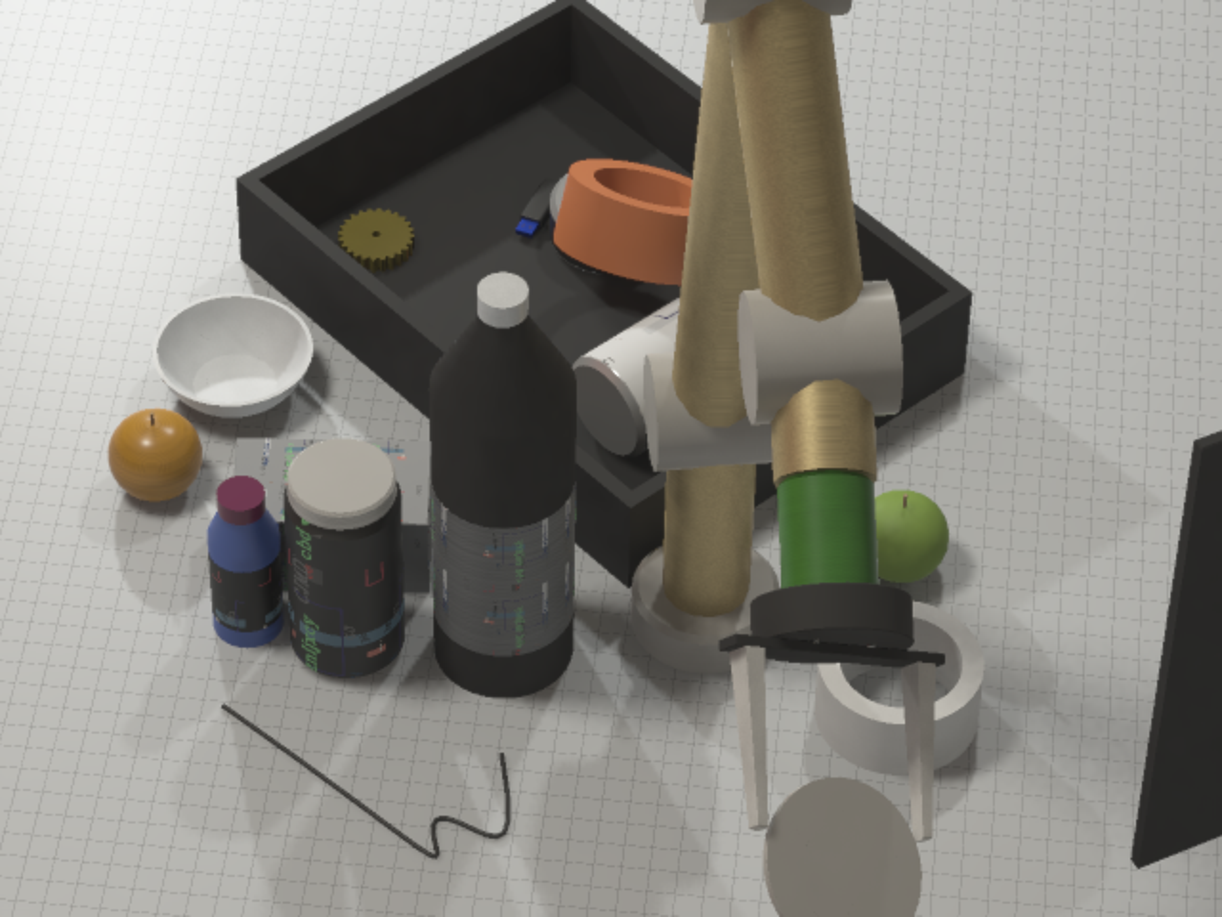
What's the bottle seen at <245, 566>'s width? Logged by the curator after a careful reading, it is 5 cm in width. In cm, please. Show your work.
Actual size = 5.0 cm, as given
There's nothing to calculate: the width is 5.0 cm.
